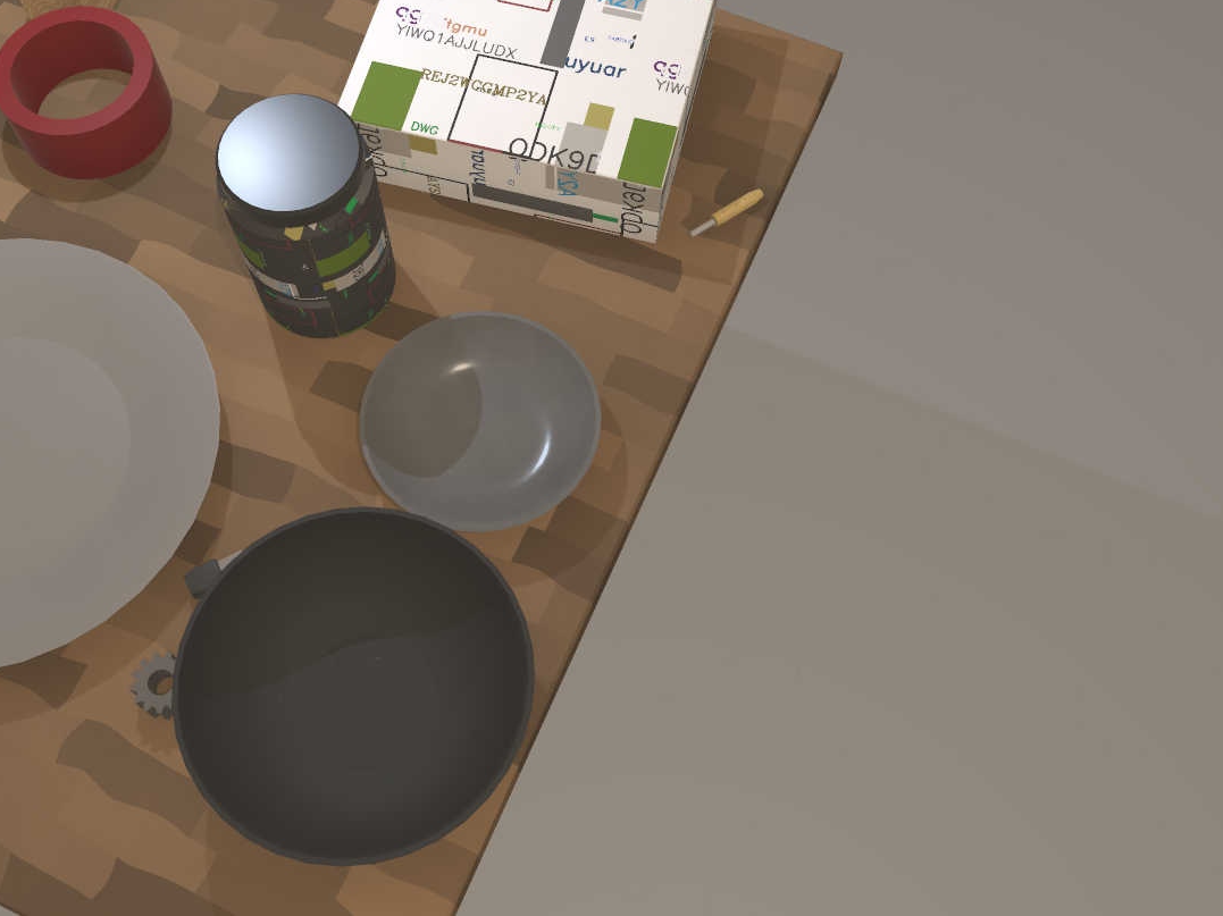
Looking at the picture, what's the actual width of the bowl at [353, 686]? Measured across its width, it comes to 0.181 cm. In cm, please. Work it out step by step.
0.181 cm can't be right, so I'll go by the picture.
Distance from the camera ≈ 69.2 cm
Opposite edges: (221, 818), (483, 555)
Apparent size = √((483 - 221)² + (818 - 555)²) = 371 px
Focal length ≈ 1380 px
Actual size = distance from the camera × apparent size / focal length = 69.2 × 371 / 1380 = 18.6 cm
